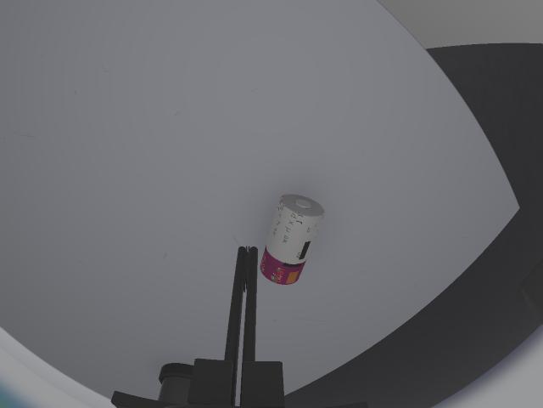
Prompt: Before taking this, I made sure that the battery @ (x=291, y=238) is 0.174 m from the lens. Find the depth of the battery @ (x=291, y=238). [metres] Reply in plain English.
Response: Using the given value, 0.174 m.

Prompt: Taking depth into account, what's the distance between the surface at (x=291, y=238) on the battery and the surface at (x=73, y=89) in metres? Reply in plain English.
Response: I get 0.206 m.

